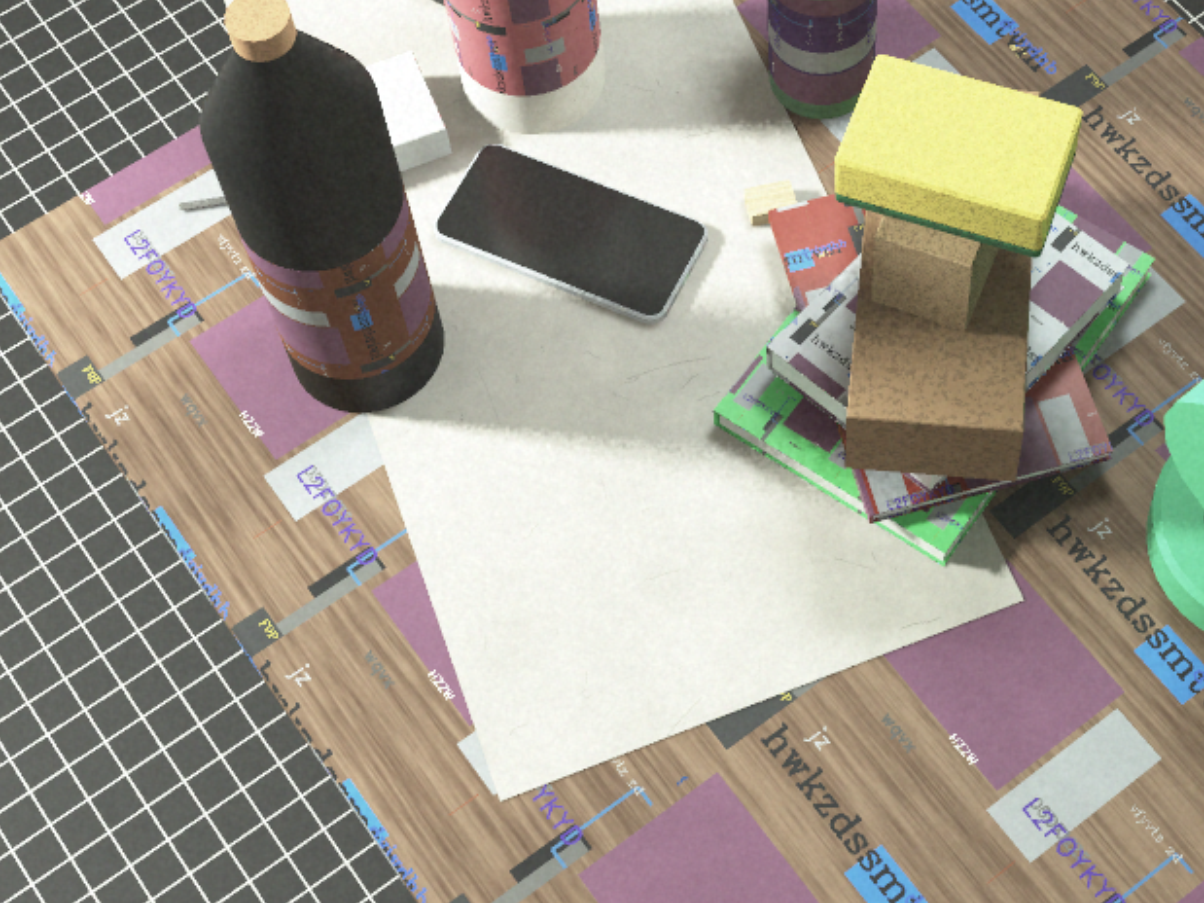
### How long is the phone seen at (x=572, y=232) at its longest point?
0.15 meters

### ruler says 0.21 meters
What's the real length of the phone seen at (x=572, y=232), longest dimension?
0.21 meters

